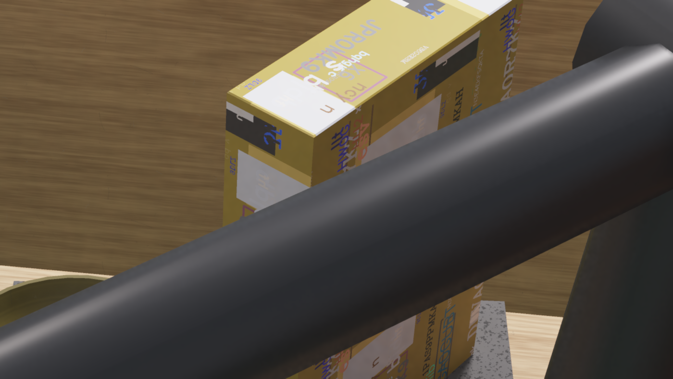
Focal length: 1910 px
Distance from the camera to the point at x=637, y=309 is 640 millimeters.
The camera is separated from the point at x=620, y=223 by 632 millimeters.
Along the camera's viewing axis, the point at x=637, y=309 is 640 millimeters out.
